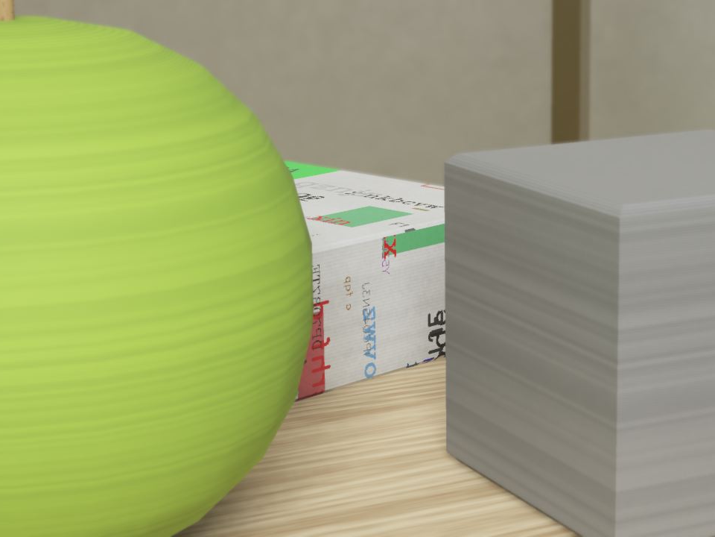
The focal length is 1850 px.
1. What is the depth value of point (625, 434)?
245 millimetres
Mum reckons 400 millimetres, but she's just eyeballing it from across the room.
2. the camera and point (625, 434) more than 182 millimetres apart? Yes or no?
yes
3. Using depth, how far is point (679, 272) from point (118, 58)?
78 millimetres
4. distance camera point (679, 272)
244 millimetres
